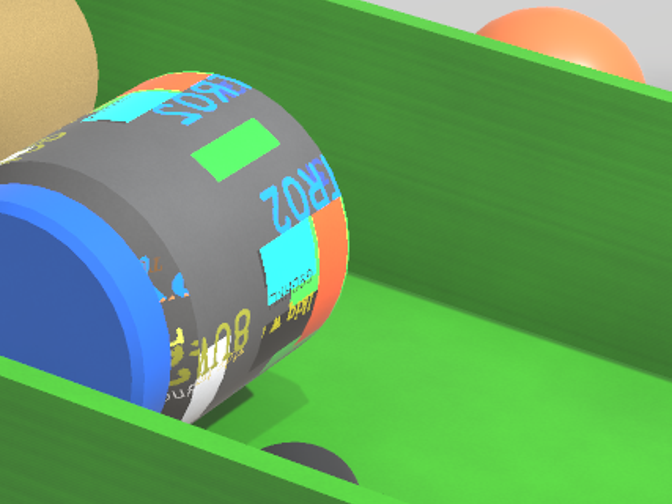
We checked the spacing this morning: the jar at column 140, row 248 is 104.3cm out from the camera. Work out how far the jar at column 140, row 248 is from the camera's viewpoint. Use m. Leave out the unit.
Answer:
1.043
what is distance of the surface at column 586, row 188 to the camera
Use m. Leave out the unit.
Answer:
1.218
